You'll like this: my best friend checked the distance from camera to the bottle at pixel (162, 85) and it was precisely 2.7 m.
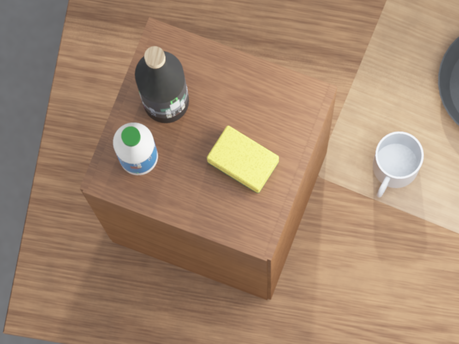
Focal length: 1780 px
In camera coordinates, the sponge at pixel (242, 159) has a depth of 2.9 m.
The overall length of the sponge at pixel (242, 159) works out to 0.1 m.
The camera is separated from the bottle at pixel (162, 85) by 2.7 m.
